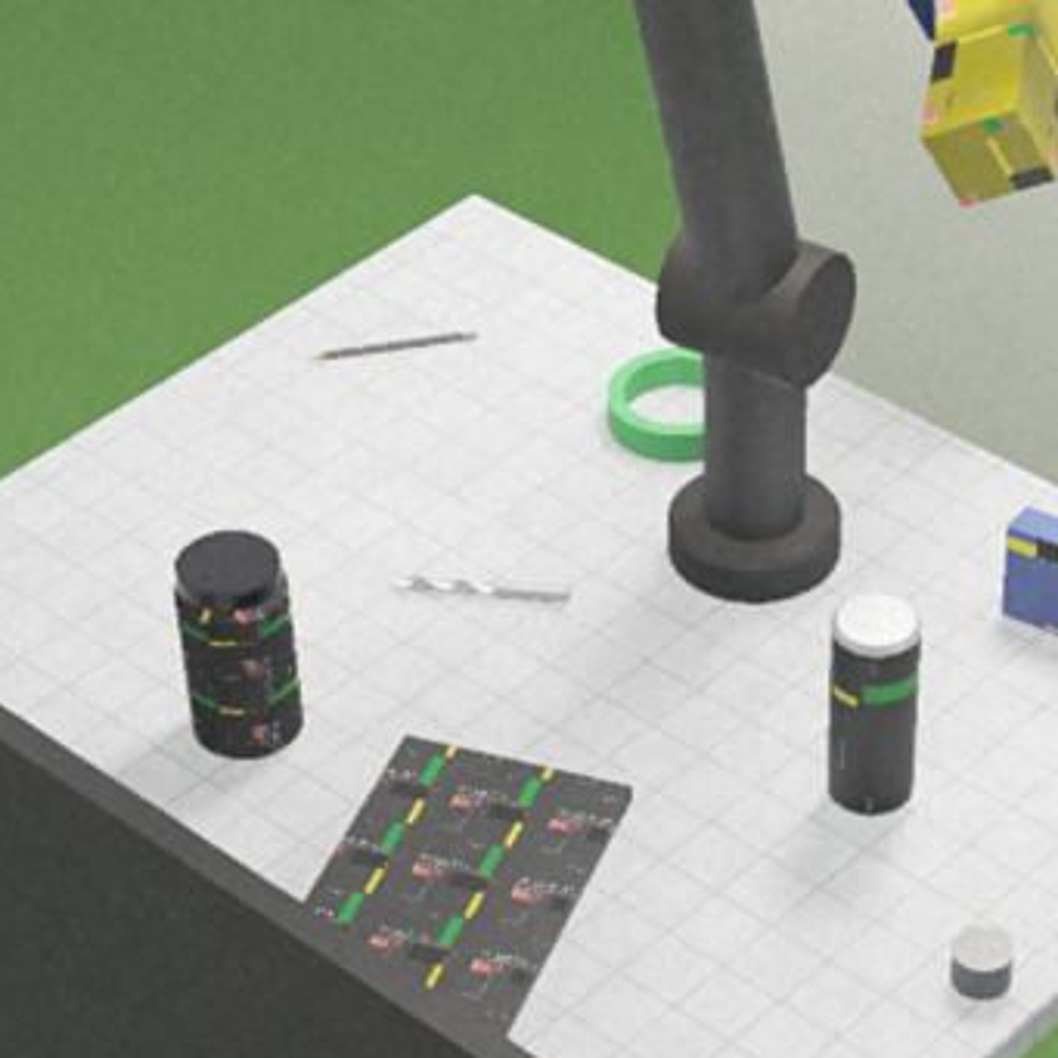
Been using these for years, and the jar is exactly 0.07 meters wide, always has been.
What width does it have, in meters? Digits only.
0.07
